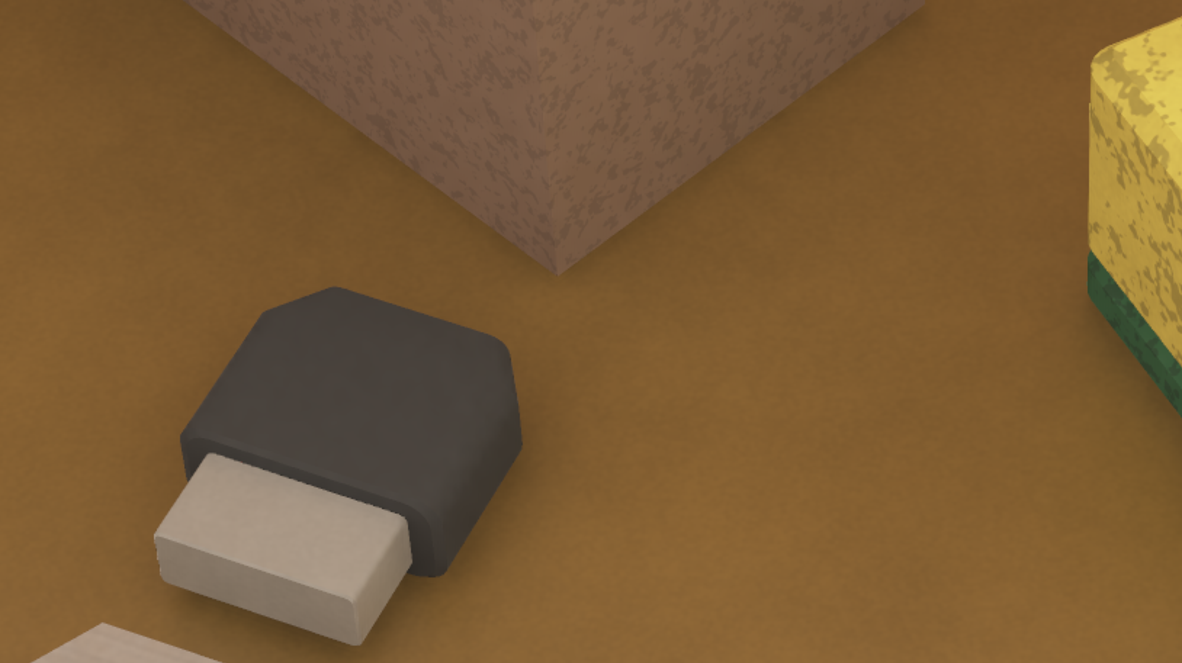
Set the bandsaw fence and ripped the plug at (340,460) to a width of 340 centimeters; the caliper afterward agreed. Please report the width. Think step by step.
340 centimeters can't be right, so I'll go by the picture.
Depth ≈ 52.2 cm
Endpoints: (195, 414), (482, 510)
Span in pixels = √((482 − 195)² + (510 − 414)²) = 303 px
Focal length ≈ 5610 px
Physical span = depth × span in pixels ÷ focal length = 52.2 × 303 ÷ 5610 = 2.8 cm
